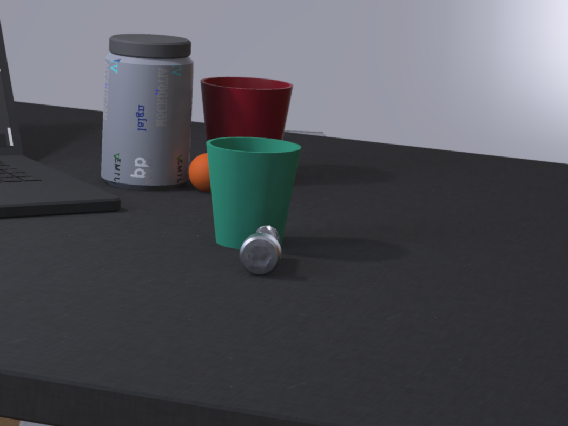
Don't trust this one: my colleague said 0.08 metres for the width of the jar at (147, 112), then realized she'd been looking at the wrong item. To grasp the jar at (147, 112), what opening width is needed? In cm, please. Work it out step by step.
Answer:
Depth ≈ 169.6 cm
Edges: (103, 110), (191, 114)
Size in pixels = √((191 - 103)² + (114 - 110)²) = 88 px
Focal length ≈ 1840 px
Actual size = depth × size in pixels / focal length = 169.6 × 88 / 1840 = 8.1 cm
